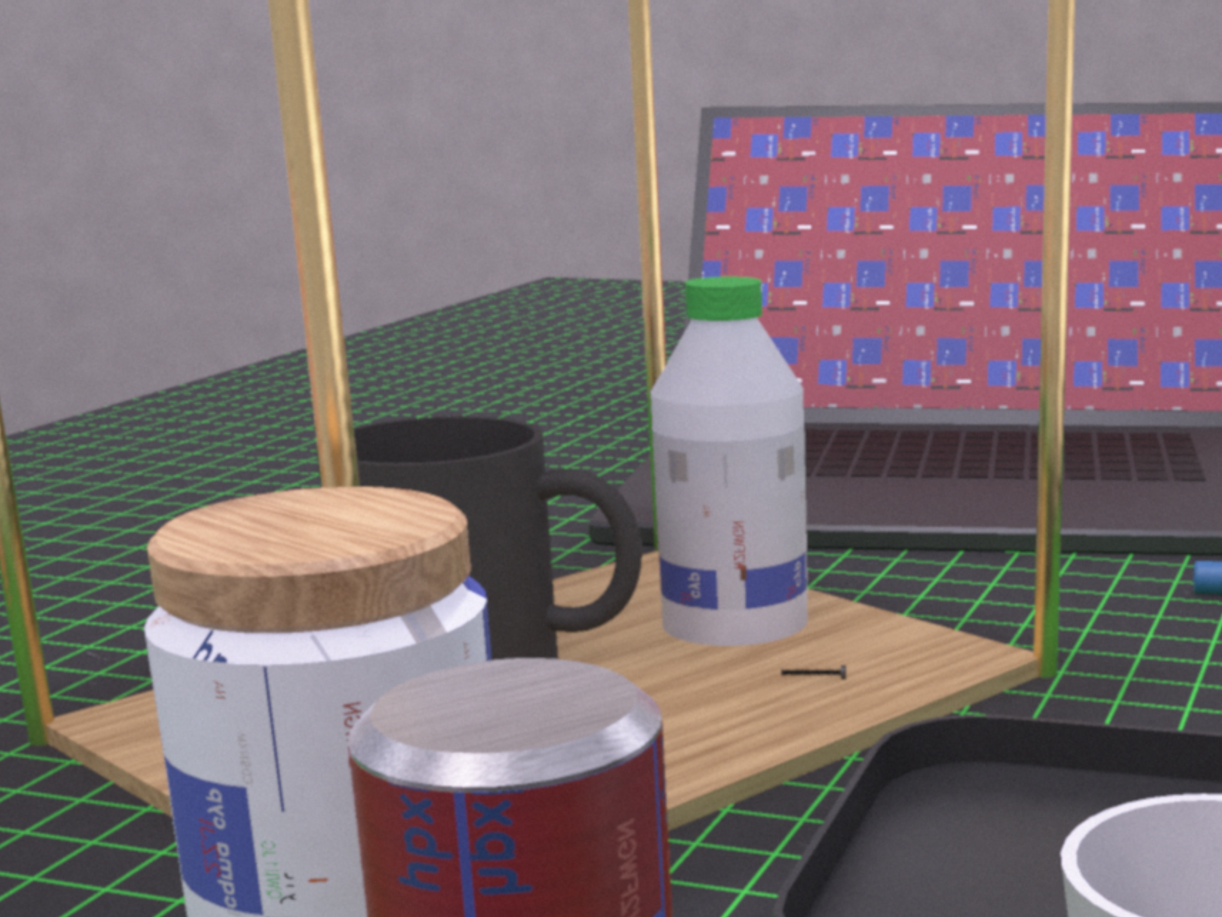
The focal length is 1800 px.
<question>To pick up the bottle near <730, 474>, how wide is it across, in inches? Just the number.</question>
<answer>2.3</answer>
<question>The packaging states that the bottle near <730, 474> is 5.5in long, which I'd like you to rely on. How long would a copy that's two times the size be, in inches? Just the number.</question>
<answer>11</answer>
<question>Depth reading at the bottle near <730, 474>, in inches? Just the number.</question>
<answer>26.7</answer>
